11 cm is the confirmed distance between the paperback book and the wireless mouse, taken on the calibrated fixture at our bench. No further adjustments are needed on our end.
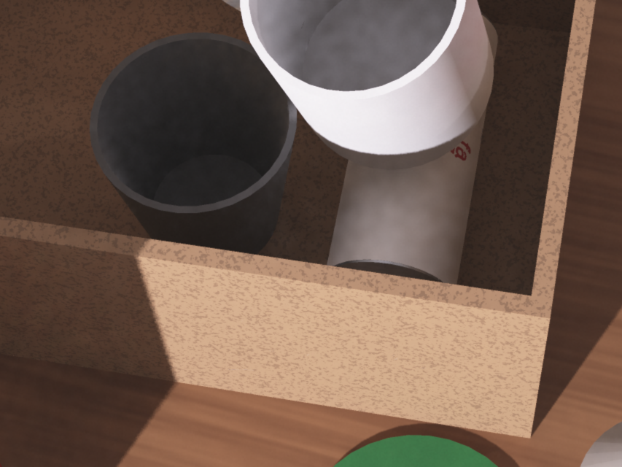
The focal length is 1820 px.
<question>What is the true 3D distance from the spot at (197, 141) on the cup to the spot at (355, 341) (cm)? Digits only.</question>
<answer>15</answer>
